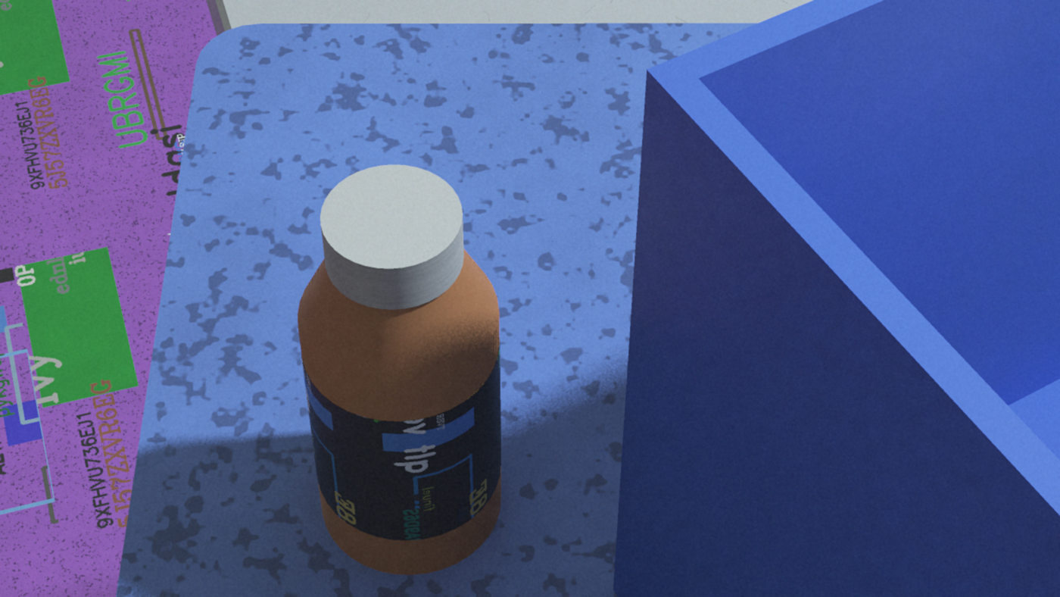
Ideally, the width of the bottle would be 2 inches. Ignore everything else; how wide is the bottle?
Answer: 1.7 inches
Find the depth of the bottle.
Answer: 17 inches
